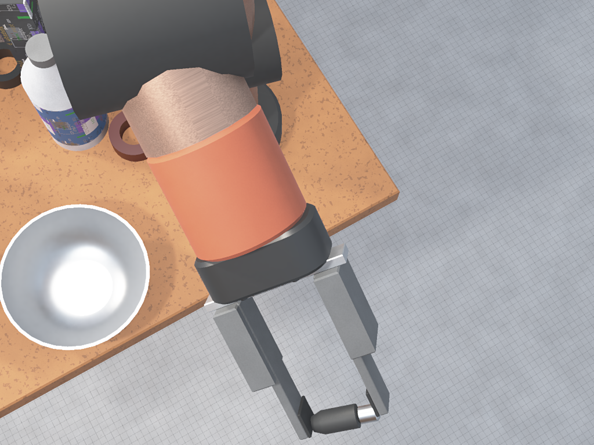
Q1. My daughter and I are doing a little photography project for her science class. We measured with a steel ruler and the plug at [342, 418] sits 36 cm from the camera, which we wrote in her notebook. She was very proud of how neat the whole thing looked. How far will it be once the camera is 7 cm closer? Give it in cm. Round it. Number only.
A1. 29

